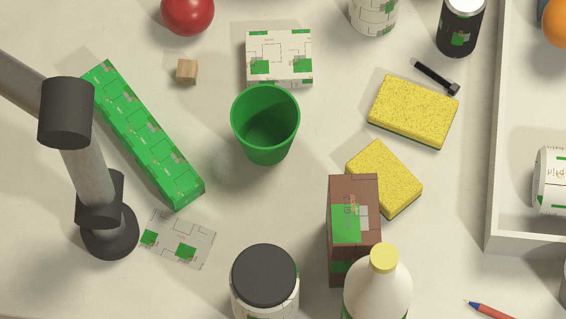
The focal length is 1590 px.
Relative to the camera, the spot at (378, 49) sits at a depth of 2.07 m.
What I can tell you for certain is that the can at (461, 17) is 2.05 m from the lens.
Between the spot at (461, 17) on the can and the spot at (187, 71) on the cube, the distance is 0.38 m.
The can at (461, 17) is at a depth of 2.05 m.
